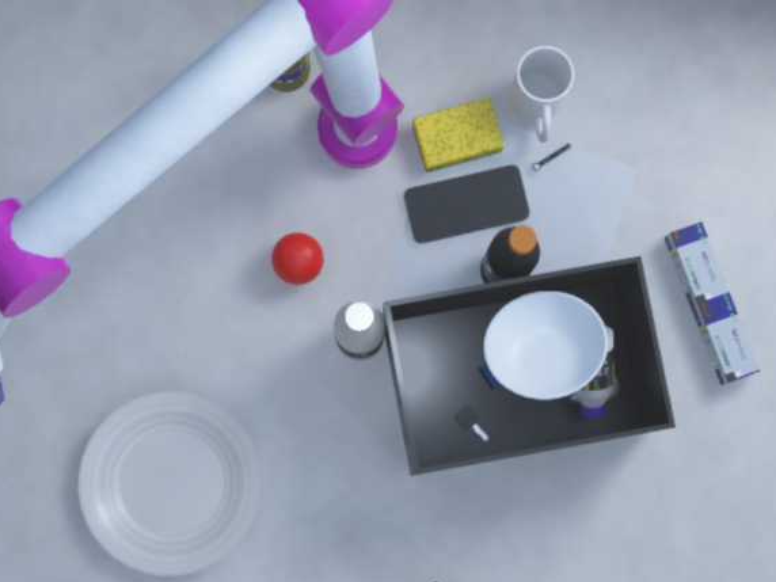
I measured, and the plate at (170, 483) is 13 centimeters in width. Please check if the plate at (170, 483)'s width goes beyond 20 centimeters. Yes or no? no
